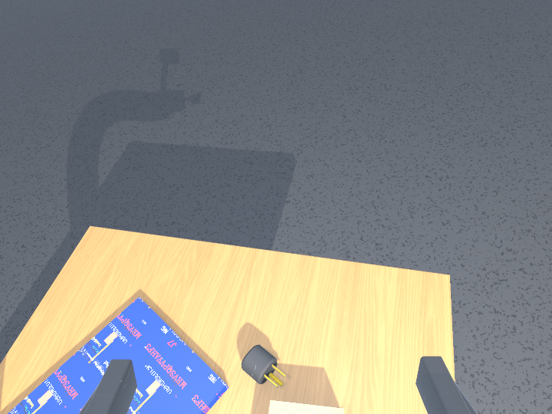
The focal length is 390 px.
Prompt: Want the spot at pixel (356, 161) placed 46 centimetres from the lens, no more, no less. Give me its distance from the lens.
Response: about 160 centimetres

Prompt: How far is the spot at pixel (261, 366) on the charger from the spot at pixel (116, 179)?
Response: about 149 centimetres

